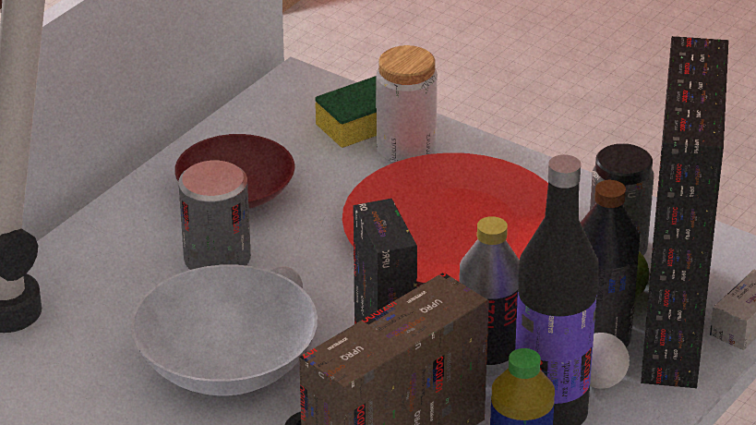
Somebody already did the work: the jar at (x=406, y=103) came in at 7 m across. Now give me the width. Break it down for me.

7 m can't be right, so I'll go by the picture.
Depth ≈ 263.9 cm
Endpoints: (377, 103), (436, 103)
Apparent size = 436 - 377 = 59 px
Focal length ≈ 2320 px
Physical size = depth × apparent size / focal length = 263.9 × 59 / 2320 = 6.7 cm
